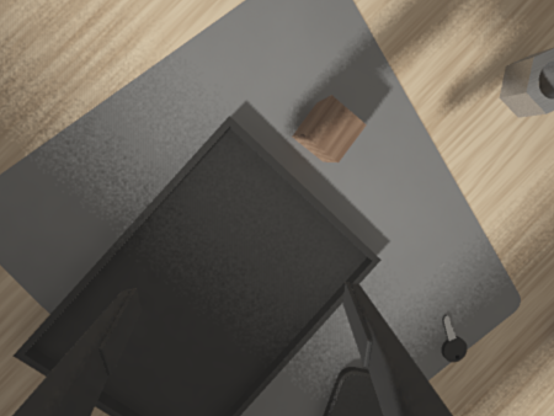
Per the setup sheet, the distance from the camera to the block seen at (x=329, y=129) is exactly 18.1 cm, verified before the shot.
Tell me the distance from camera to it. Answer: 18.1 cm
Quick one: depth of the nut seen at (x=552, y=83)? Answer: 22.5 cm
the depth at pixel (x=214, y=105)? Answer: 19.3 cm
